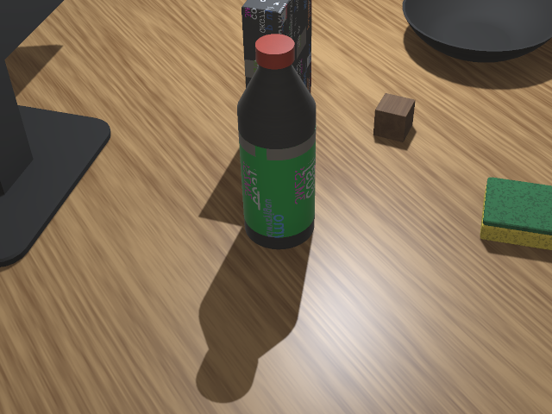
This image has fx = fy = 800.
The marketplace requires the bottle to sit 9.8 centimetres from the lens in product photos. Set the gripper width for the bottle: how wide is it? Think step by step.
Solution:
Distance: about 65.7 cm
Edge pixels: (239, 141), (315, 141)
Size in pixels = 315 - 239 = 76 px
Real size = distance * size in pixels / focal length = 65.7 * 76 / 800 = 6.2 cm
